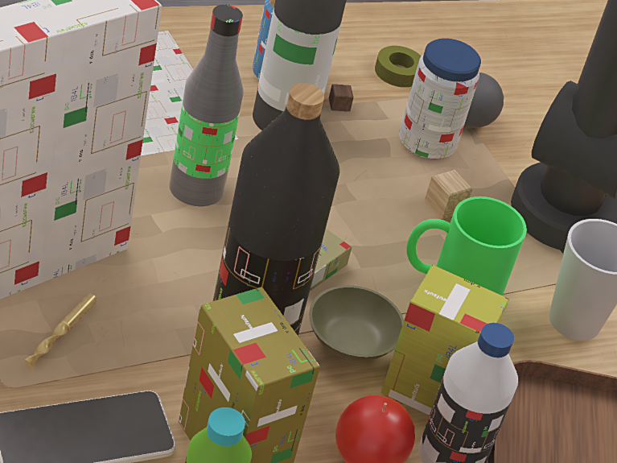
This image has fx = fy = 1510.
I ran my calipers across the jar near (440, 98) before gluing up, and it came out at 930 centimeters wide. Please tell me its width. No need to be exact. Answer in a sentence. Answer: That 930 centimeters doesn't fit this picture. I'd estimate 7 centimeters.
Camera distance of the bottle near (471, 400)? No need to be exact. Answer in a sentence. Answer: I'd estimate 134 centimeters.
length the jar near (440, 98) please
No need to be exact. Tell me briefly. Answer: 14 centimeters, roughly.
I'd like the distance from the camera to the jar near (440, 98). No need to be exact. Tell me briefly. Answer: 170 centimeters or so.
